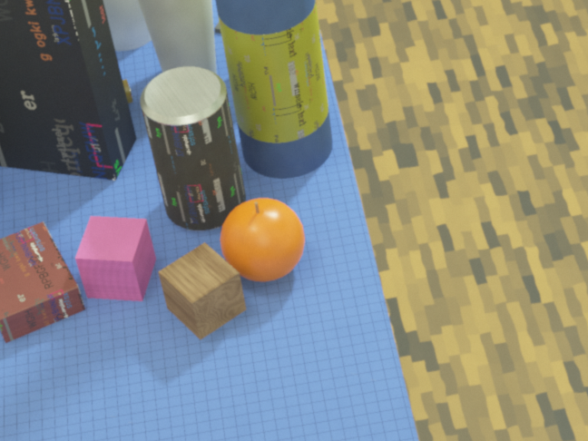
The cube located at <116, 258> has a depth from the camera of 1163 millimeters.
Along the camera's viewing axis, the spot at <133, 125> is 1336 millimeters out.
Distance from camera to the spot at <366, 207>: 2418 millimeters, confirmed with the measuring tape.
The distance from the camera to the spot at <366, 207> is 2418 millimeters.
